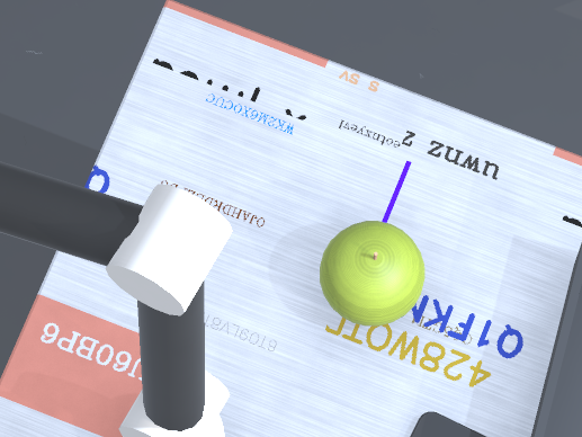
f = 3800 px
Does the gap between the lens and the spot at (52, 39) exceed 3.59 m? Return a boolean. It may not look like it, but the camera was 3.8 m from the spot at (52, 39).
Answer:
True
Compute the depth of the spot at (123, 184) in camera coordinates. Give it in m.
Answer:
2.97 m.
